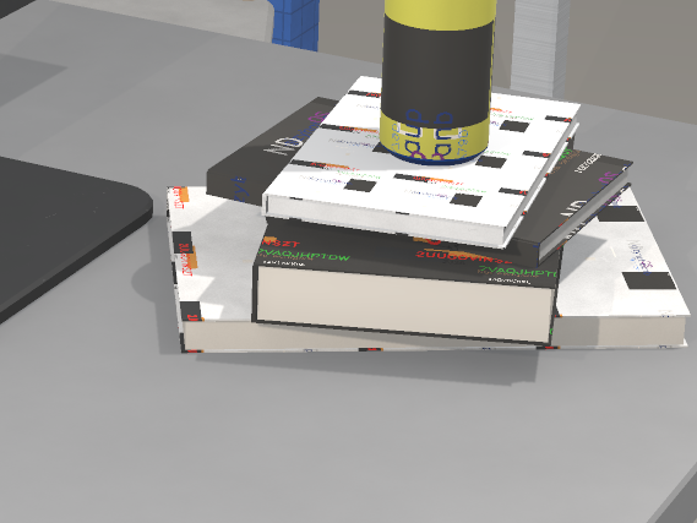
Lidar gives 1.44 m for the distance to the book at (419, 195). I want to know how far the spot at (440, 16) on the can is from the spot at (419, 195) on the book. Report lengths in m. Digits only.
0.08
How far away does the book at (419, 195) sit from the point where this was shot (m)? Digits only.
1.44
